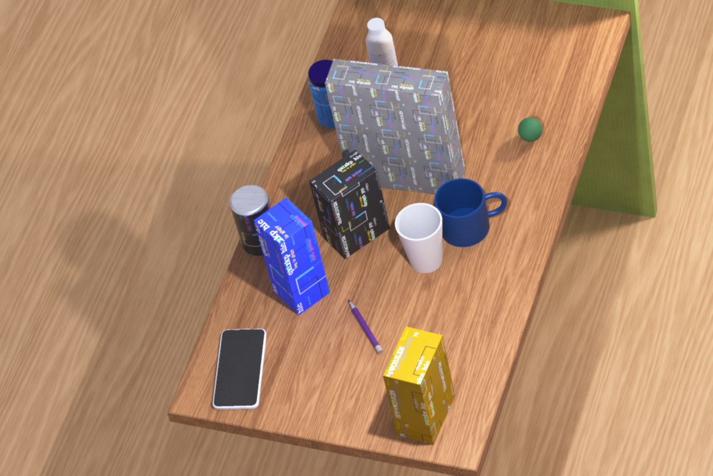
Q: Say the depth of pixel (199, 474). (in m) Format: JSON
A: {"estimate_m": 5.11}
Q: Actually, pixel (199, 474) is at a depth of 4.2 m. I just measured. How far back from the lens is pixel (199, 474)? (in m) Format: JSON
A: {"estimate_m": 4.2}
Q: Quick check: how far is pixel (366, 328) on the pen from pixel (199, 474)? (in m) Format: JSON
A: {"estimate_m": 0.62}
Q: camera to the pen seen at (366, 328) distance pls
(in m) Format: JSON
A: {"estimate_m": 3.7}
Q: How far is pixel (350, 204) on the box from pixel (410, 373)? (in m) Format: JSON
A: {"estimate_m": 0.33}
